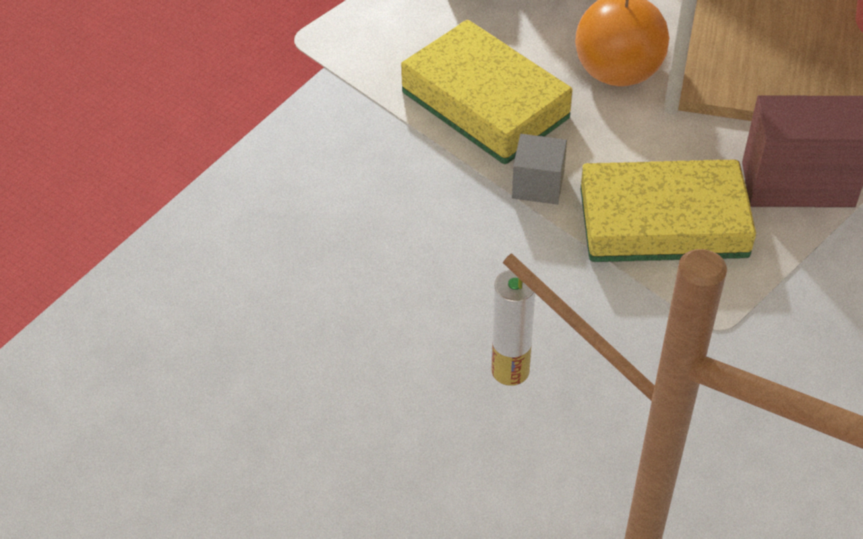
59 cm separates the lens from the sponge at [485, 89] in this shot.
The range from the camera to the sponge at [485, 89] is 59 cm.
